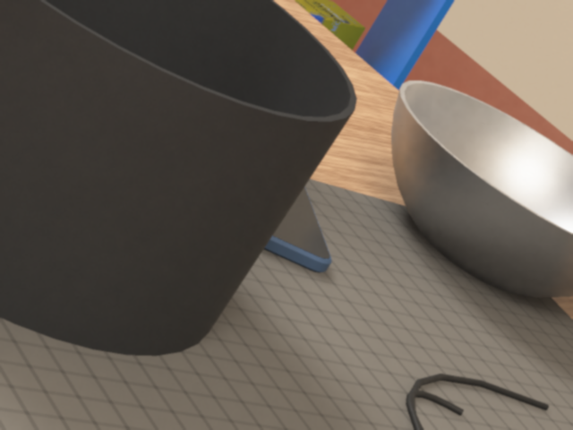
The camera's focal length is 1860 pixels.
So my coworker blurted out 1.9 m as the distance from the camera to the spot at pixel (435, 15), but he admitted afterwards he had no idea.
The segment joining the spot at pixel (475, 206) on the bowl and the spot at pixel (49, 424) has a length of 0.39 m.
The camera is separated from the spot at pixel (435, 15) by 2.24 m.
